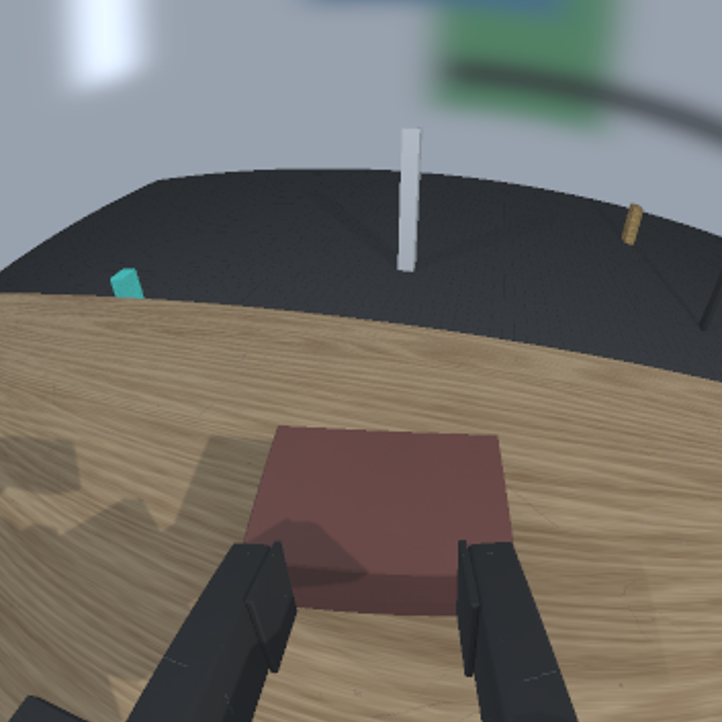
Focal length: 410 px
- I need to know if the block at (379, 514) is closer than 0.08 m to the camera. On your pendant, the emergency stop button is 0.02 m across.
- No.
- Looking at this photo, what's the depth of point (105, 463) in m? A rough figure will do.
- 0.19 m.
